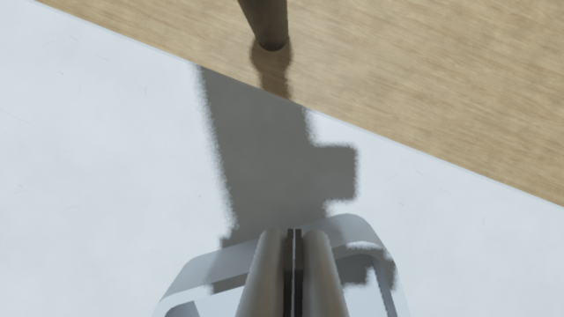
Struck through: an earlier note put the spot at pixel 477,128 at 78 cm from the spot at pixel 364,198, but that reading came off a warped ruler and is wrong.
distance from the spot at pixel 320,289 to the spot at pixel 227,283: 11.6 cm
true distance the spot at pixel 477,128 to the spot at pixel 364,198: 86.9 cm
